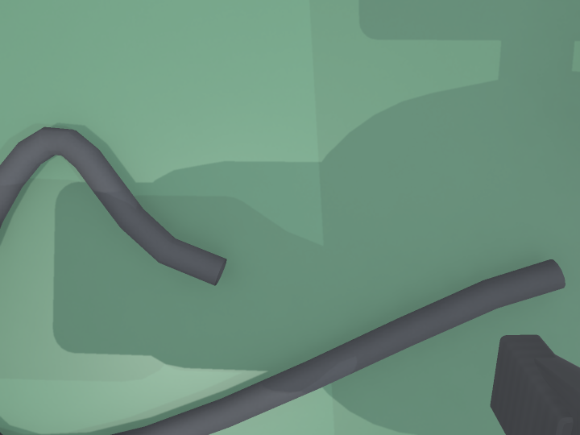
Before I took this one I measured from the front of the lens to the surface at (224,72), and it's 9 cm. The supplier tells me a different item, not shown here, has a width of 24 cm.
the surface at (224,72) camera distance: 9 cm.
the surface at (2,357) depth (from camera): 10 cm.
